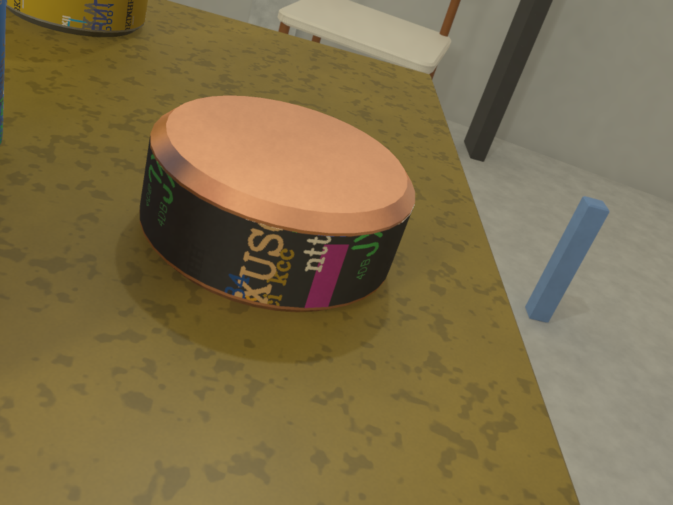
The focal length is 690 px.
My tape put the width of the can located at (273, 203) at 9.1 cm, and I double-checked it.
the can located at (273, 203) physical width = 9.1 cm
